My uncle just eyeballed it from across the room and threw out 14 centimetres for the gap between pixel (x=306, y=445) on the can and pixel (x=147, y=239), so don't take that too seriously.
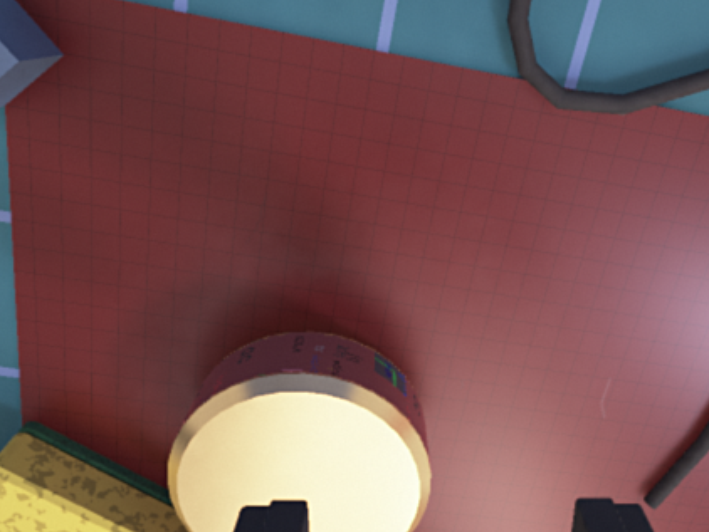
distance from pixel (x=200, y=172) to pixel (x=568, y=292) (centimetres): 12.8
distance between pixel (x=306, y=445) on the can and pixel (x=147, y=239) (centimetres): 8.4
